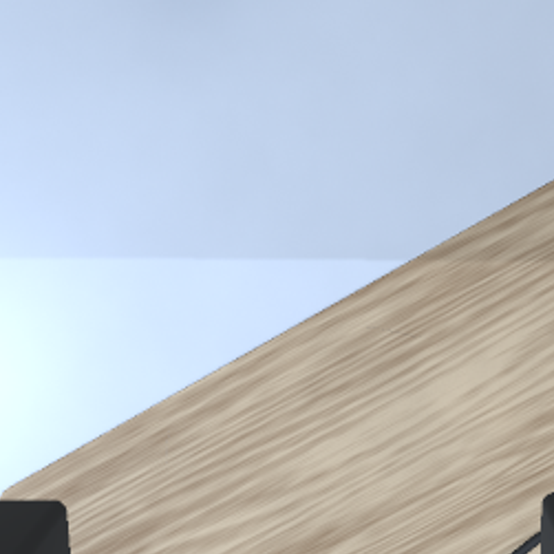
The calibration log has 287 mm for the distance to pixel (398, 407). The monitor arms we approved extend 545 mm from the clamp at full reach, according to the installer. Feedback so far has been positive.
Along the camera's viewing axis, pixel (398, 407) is 287 mm out.
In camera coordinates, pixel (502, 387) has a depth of 283 mm.
